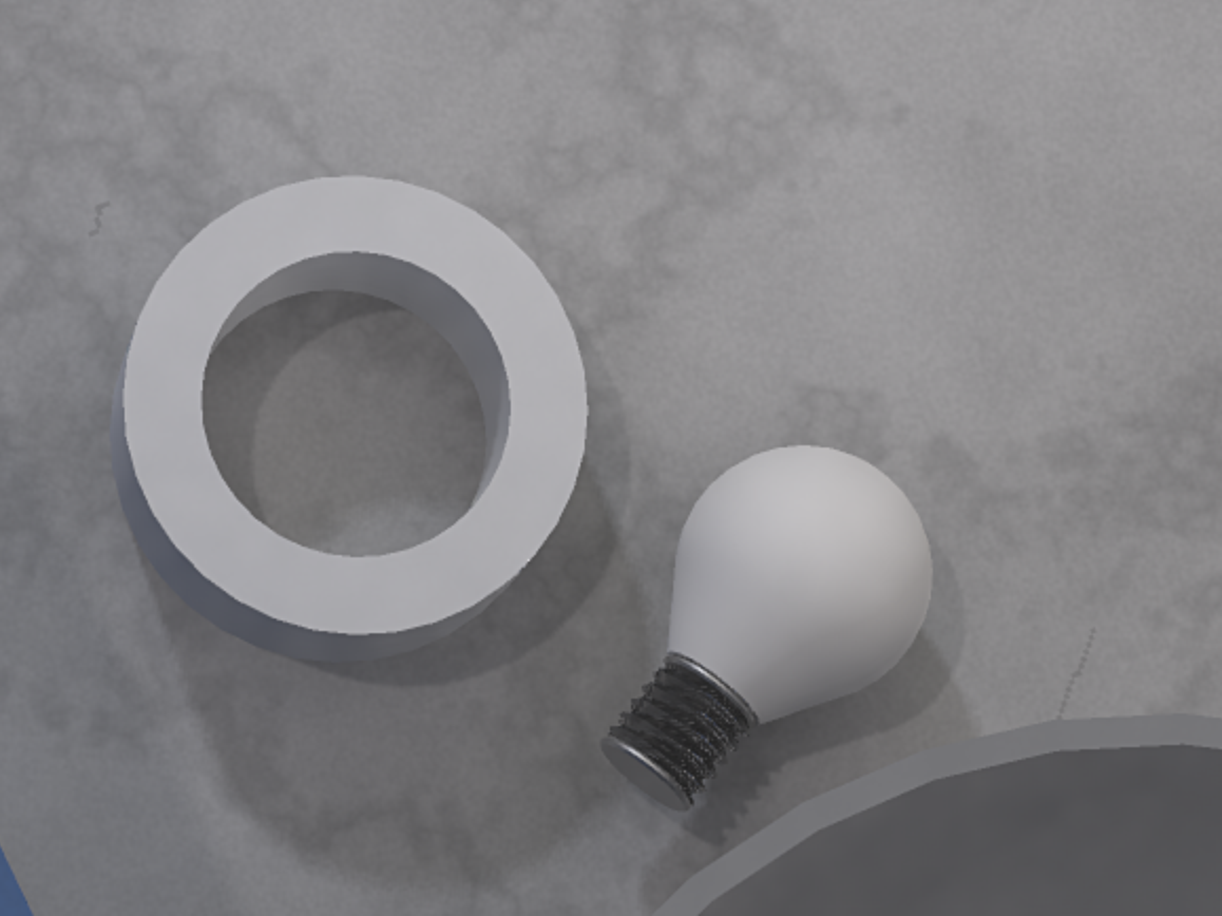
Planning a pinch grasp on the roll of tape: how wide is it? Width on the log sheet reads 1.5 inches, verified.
1.5 inches wide.
